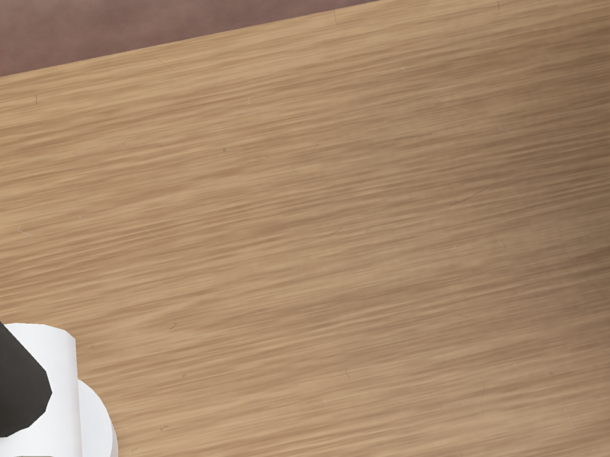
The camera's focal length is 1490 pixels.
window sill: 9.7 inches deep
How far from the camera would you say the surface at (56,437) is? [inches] 29.3
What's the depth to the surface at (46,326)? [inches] 30.2
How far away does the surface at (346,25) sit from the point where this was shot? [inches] 38.5
